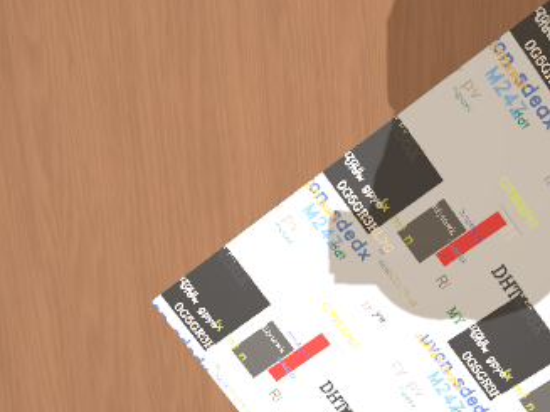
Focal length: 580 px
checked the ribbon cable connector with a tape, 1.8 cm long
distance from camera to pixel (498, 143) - 29.4 cm.
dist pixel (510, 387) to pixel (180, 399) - 19.3 cm.
